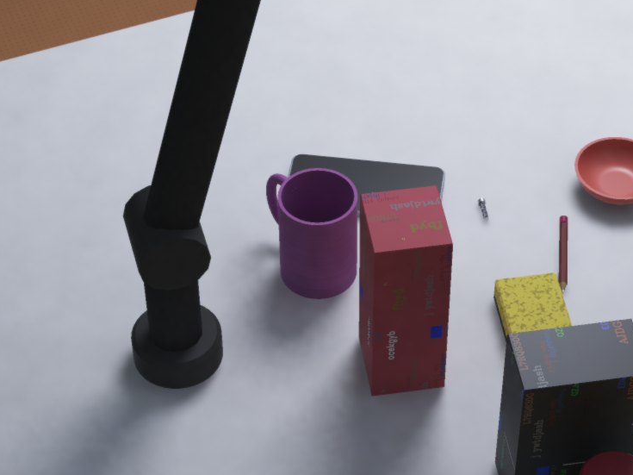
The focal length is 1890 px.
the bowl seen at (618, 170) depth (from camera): 6.2 feet
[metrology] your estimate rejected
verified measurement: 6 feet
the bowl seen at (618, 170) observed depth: 6 feet
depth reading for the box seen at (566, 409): 4.8 feet
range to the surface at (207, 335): 5.4 feet
